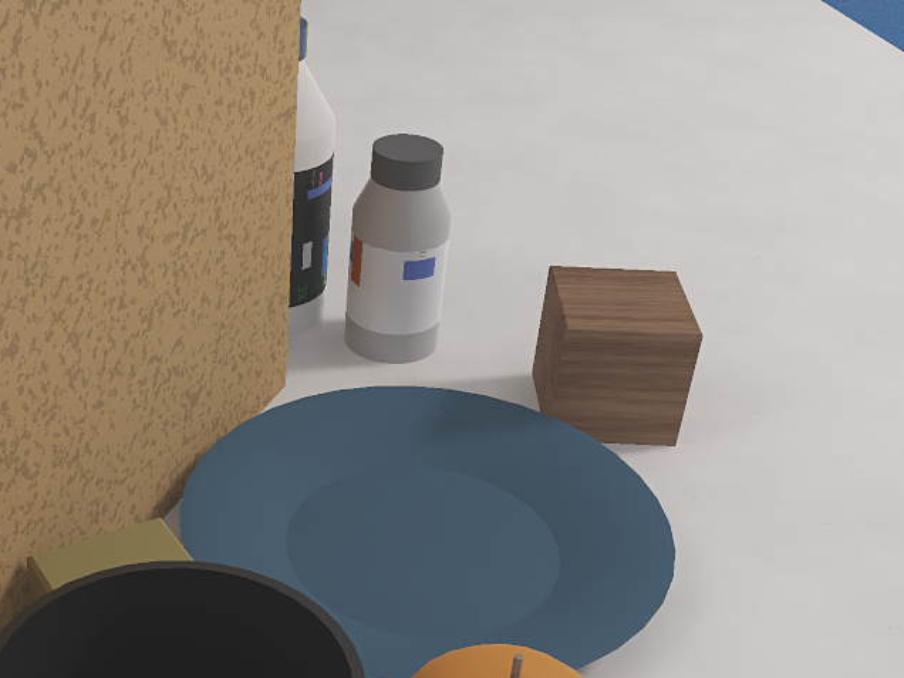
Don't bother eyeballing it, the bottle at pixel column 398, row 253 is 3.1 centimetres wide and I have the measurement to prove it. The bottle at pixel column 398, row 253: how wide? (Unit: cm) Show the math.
True size = 3.1 cm (your figure)
So the width is 3.1 cm.
